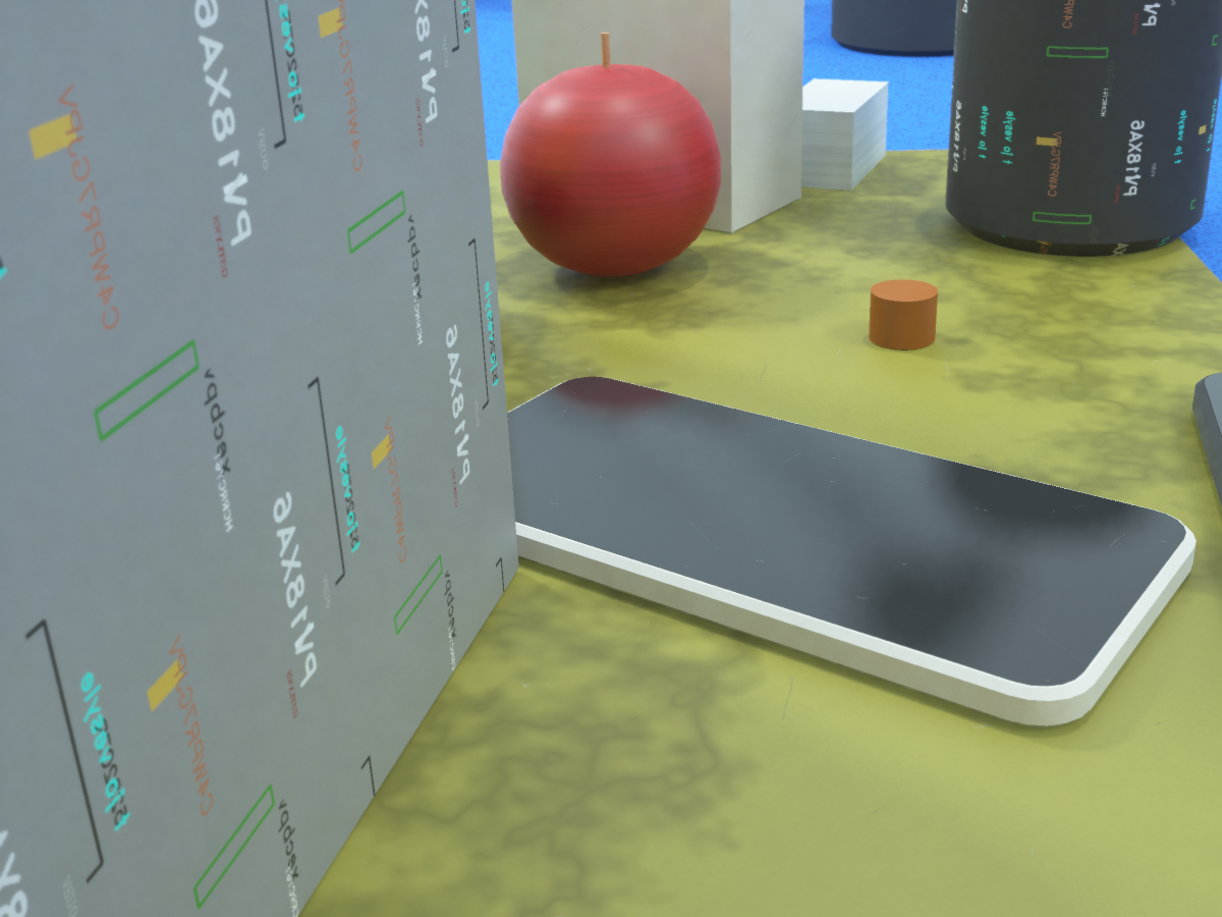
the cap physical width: 1.8 centimeters
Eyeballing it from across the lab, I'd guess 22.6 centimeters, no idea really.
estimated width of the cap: 1.8 centimeters
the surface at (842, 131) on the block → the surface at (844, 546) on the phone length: 28.8 centimeters
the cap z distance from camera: 40.1 centimeters
